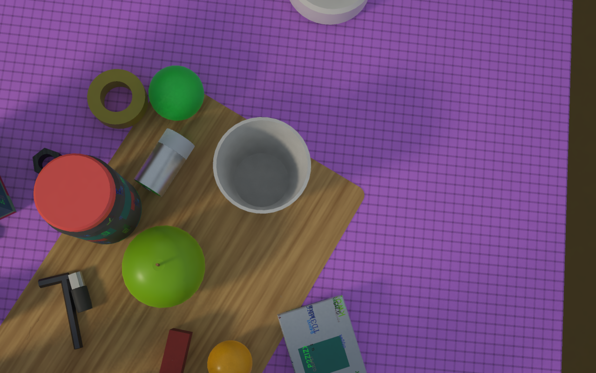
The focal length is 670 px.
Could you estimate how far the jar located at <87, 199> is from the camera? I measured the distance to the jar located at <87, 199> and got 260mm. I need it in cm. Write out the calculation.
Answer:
Depth = 26.0 cm (given)
There's nothing to calculate: the depth is 26.0 cm.
